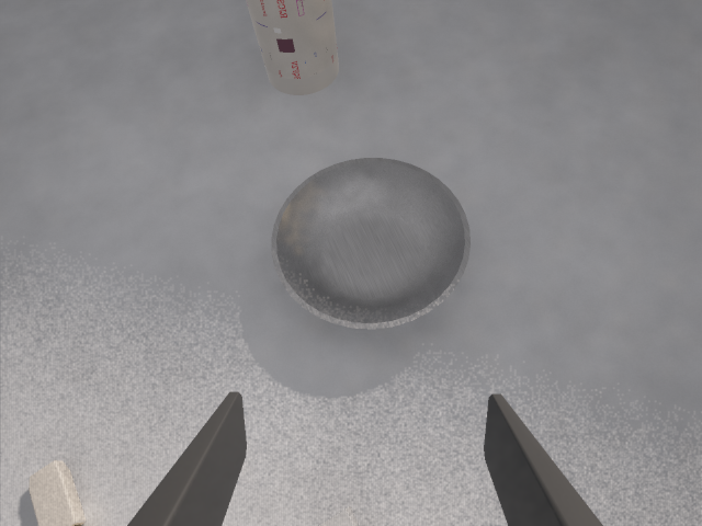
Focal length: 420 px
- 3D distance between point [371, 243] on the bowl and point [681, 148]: 216 mm
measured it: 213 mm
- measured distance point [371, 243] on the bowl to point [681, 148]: 213 mm
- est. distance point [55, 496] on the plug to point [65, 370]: 65 mm
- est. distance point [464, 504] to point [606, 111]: 269 mm
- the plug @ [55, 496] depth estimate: 198 mm
